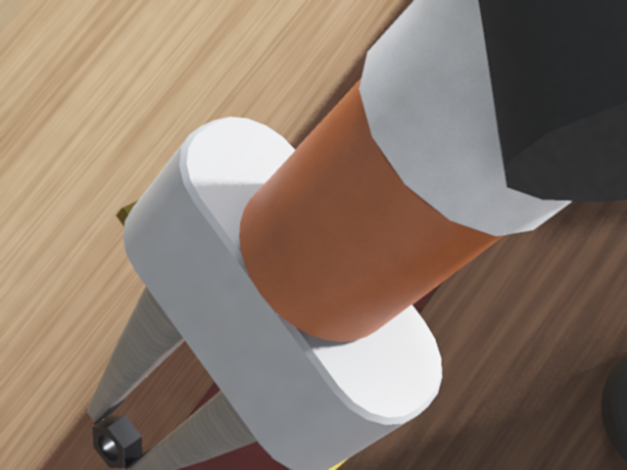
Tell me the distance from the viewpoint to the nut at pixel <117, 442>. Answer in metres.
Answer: 0.433 m
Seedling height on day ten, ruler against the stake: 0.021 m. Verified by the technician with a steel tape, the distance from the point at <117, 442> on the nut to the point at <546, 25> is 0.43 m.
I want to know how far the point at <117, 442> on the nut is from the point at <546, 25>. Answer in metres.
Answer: 0.43 m
